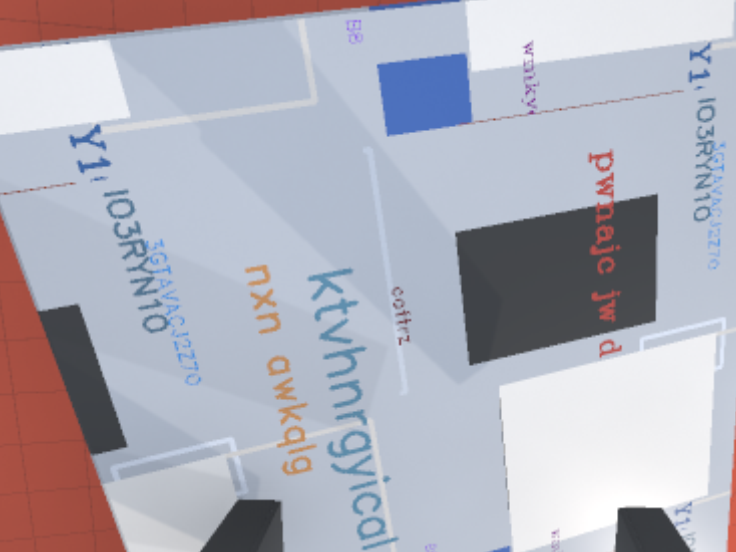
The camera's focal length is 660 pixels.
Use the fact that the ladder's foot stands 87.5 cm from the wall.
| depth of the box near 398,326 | 14.2 cm |
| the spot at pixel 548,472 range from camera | 16.2 cm |
